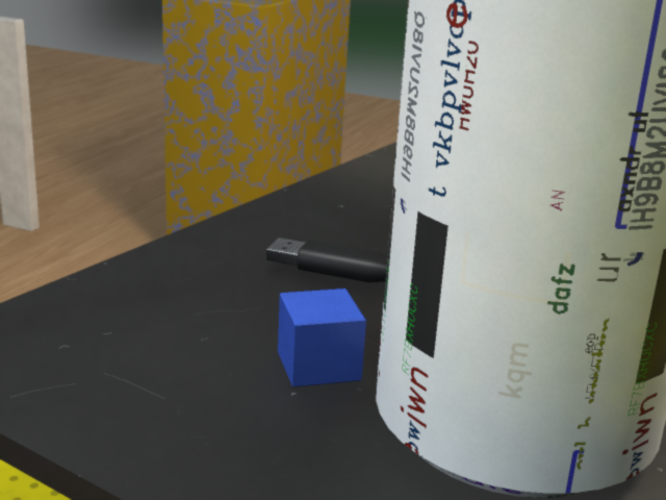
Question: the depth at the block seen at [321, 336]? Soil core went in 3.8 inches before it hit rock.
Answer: 9.8 inches

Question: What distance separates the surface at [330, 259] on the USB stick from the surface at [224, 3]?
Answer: 90 inches

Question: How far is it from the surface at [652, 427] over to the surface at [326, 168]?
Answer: 113.8 inches

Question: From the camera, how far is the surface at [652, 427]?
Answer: 8.4 inches

